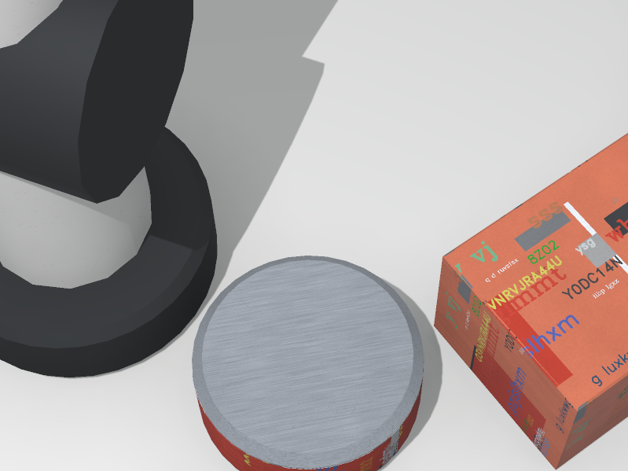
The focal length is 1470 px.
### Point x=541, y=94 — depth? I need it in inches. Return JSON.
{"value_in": 24.8}

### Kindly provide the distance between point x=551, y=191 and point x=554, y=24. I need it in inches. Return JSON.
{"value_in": 5.3}

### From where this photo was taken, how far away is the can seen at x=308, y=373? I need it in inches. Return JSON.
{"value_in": 20.9}

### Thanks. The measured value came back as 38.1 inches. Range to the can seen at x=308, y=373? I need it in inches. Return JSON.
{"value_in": 38.1}

